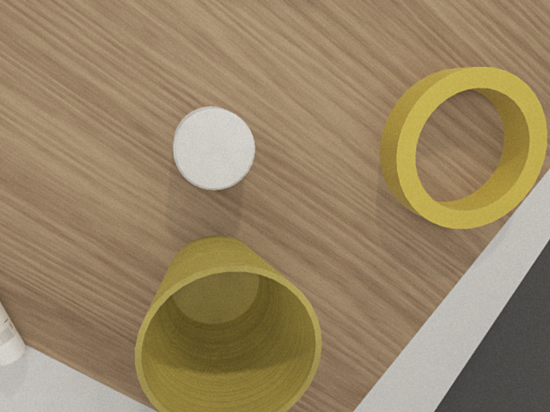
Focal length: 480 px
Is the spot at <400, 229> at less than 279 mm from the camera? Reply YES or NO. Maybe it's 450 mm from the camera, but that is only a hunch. NO
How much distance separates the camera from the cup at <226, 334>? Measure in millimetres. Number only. 308
